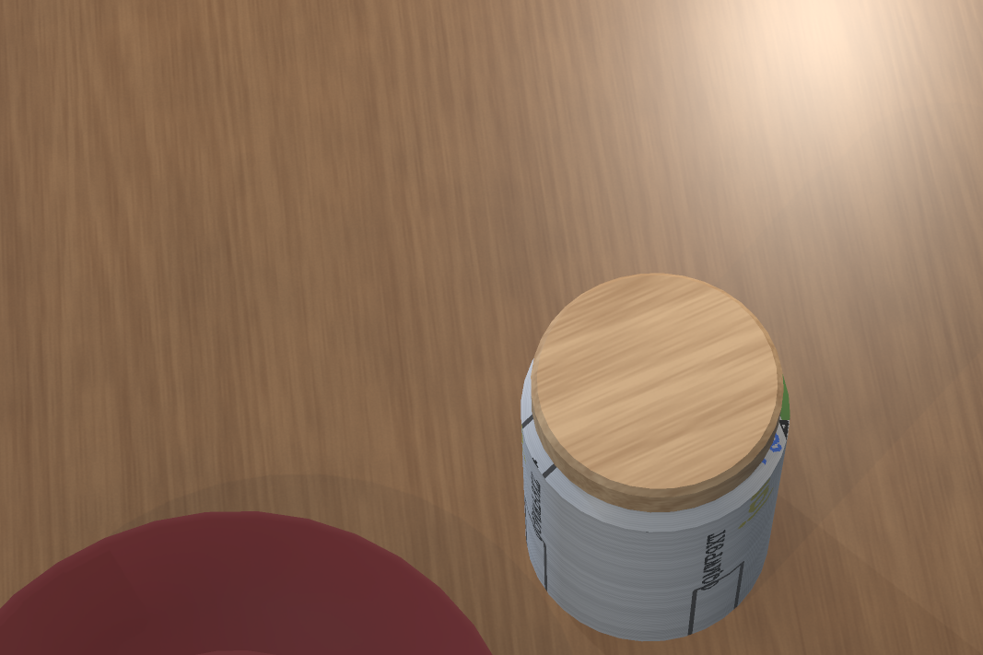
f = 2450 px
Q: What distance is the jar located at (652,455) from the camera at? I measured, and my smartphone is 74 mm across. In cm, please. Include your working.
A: True size: about 8.3 cm
Opposite edges: (522, 461), (784, 453)
Size in the image = sqrt((784 - 522)^2 + (461 - 453)^2) = 262 px
Distance = focal length * true size / size in the image = 2450 * 8.3 / 262 = 77.6 cm
